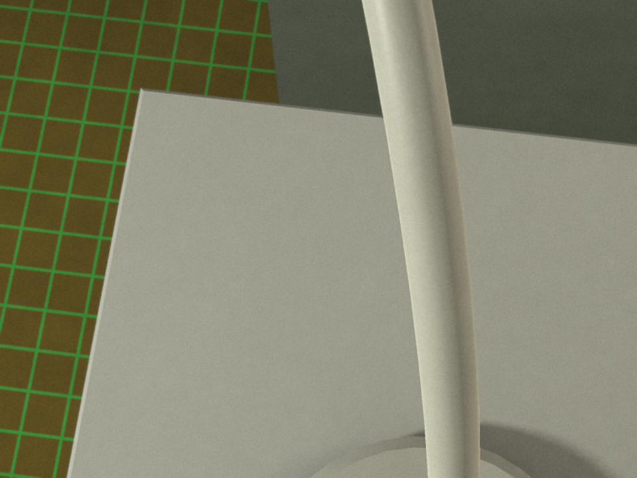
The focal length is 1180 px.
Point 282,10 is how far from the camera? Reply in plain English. Somewhere near 105.6 cm.
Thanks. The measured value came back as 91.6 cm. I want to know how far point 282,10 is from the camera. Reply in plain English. It's 91.6 cm.
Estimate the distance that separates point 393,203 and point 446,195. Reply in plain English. I get 26 cm.
